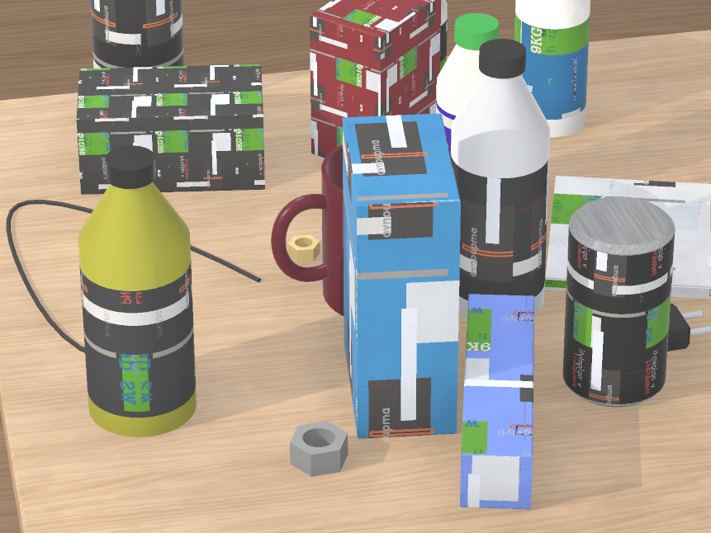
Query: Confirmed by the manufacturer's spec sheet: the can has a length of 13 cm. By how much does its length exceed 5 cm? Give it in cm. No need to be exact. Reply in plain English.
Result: Going by the figure you gave, it's 8 cm.
